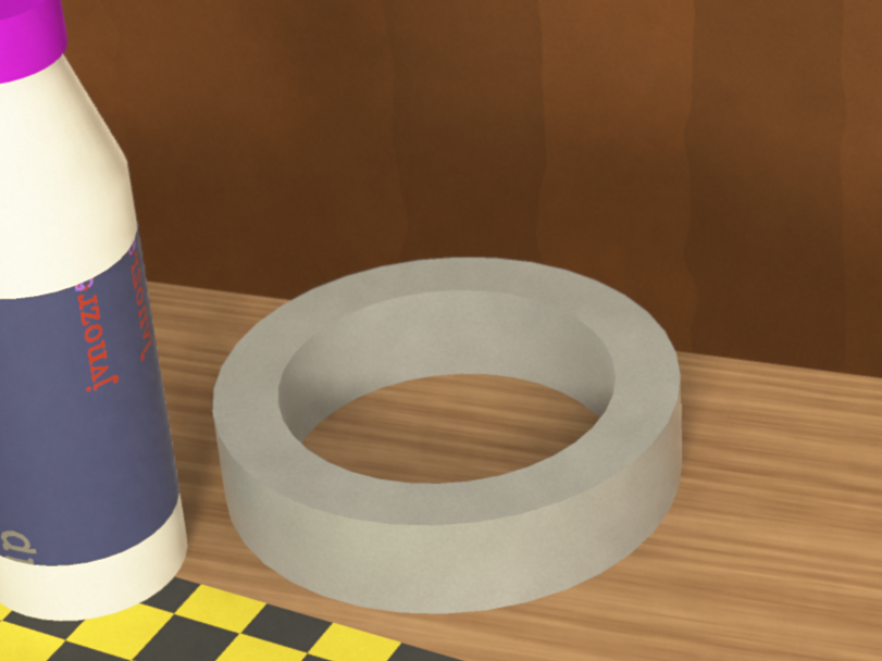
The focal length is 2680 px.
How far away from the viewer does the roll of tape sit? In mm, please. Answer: About 561 mm
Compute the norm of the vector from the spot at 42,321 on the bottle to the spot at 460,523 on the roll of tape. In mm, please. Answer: About 95 mm
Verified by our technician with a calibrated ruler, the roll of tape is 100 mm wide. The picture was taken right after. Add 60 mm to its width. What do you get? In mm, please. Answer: 160 mm
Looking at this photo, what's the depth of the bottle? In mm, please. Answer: About 523 mm
